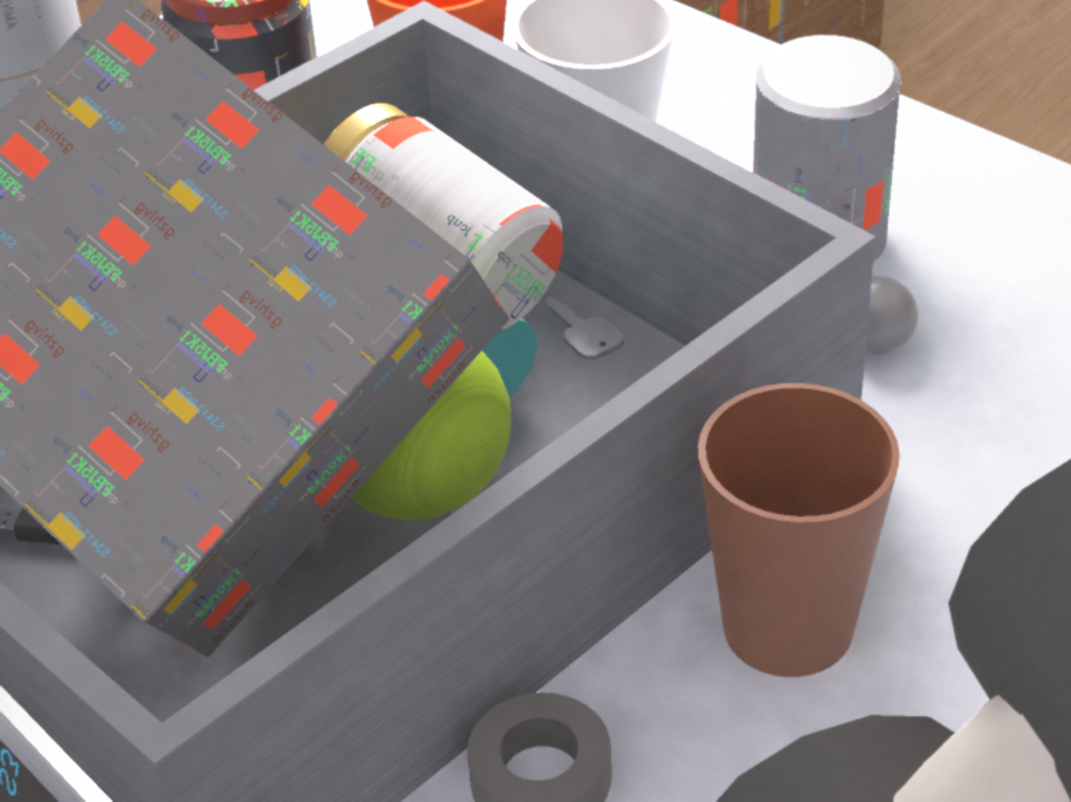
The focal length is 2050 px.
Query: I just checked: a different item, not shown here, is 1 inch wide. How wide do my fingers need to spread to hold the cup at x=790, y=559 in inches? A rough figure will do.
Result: 3 inches.
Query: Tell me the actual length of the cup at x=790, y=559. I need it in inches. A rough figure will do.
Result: 5 inches.
